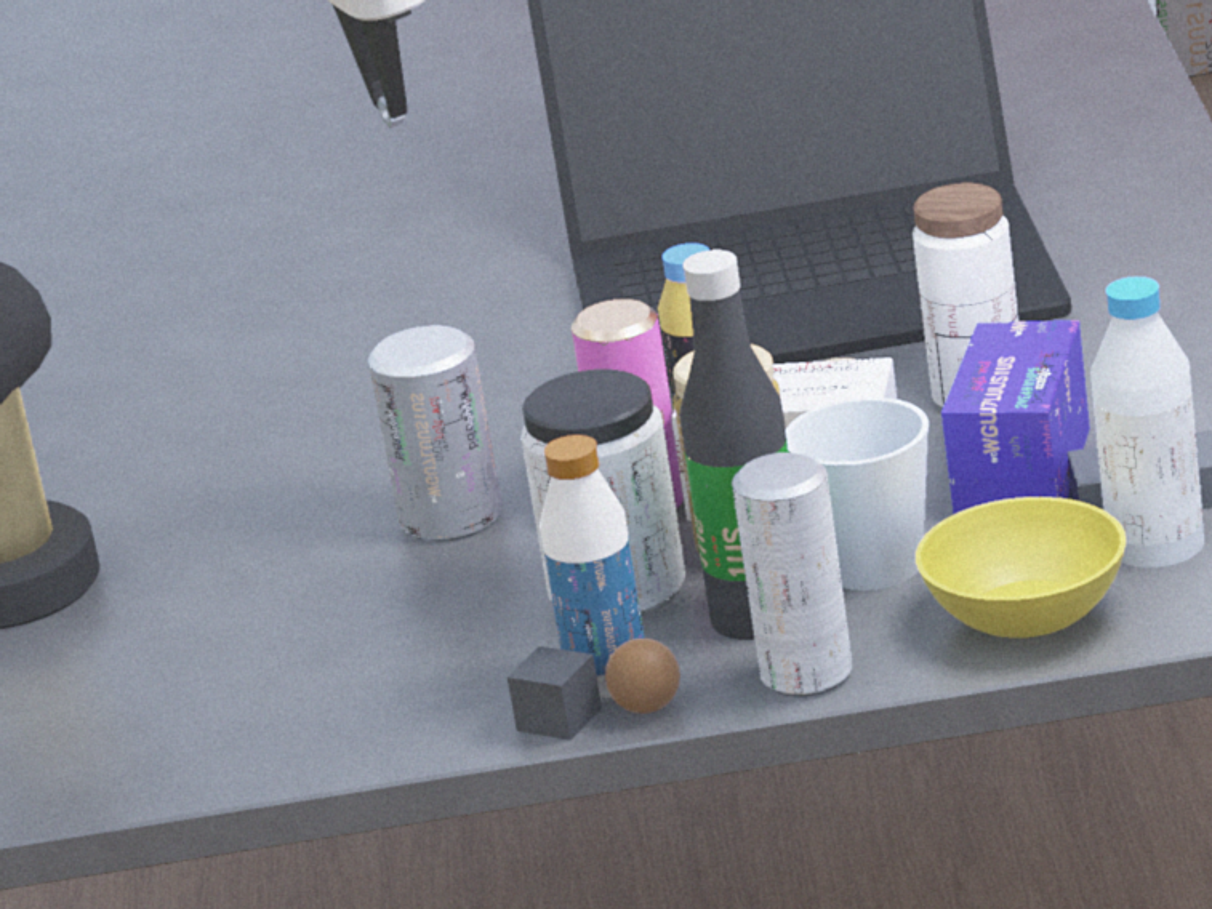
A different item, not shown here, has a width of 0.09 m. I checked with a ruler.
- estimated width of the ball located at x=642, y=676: 0.04 m.
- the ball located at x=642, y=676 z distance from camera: 2.32 m.
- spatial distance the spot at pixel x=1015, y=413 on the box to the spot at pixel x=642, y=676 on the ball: 0.3 m.
